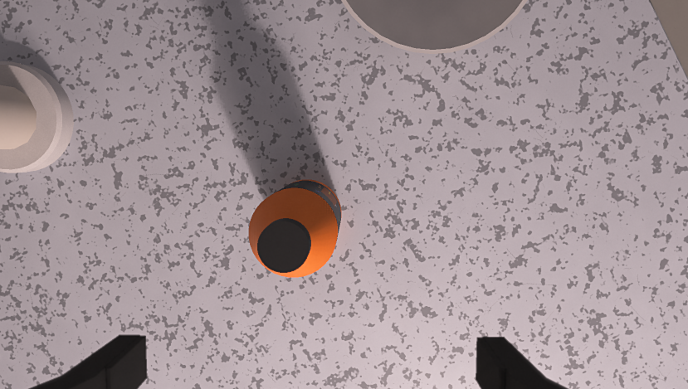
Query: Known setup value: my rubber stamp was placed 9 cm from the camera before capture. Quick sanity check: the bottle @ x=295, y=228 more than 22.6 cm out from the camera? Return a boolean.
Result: true
